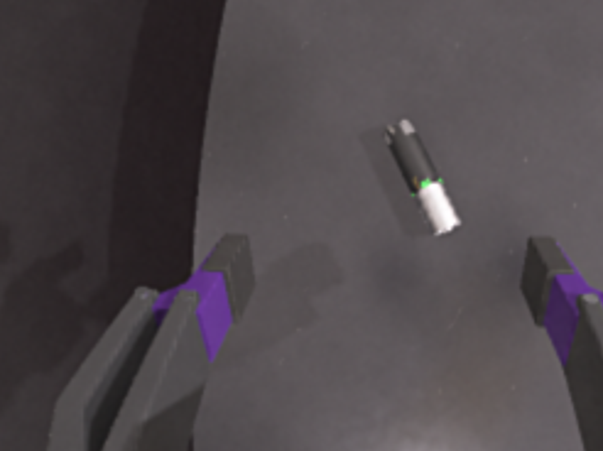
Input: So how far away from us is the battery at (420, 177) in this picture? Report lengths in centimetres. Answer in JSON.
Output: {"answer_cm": 24}
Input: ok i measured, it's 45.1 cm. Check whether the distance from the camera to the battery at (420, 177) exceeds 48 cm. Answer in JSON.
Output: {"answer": false}
